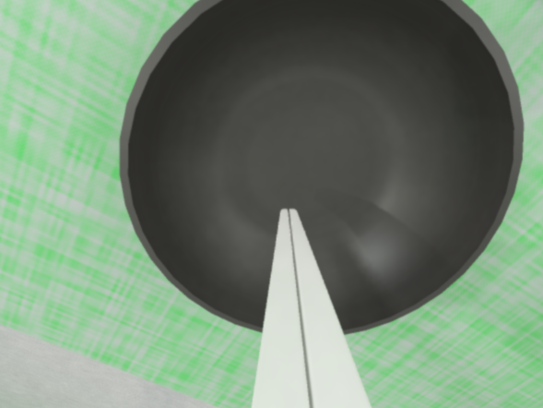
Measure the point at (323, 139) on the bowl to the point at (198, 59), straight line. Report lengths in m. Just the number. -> 0.063
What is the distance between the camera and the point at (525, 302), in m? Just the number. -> 0.176
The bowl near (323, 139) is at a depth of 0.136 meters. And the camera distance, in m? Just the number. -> 0.136
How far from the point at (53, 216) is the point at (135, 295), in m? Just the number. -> 0.067
